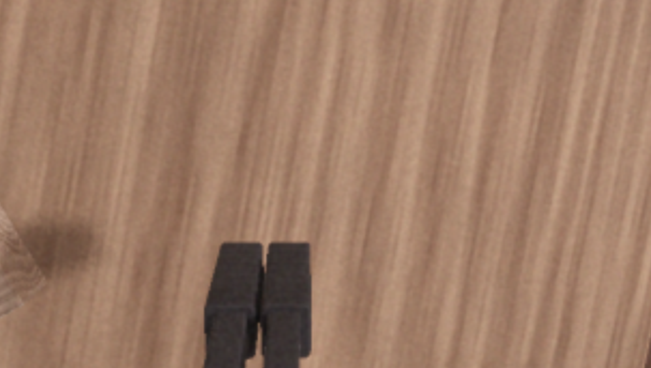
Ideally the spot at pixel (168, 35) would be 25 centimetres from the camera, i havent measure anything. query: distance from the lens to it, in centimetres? 21.4 centimetres
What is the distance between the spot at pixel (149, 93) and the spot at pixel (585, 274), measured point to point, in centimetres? 15.3 centimetres
